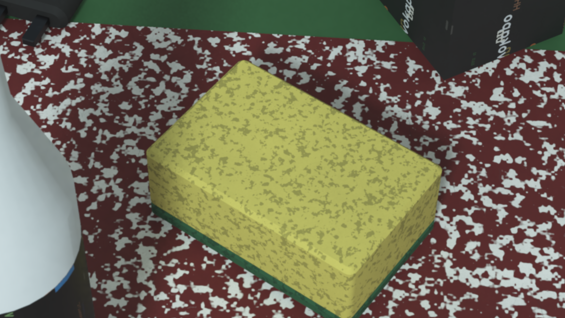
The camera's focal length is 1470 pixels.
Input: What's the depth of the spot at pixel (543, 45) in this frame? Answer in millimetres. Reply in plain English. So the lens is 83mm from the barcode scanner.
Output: I'd say 698mm.
